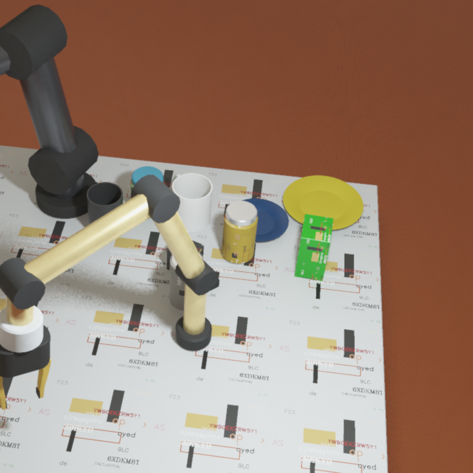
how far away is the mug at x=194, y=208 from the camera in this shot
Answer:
about 1.9 m
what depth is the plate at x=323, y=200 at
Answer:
about 2 m
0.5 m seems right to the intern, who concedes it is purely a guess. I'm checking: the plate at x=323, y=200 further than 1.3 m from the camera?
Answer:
yes
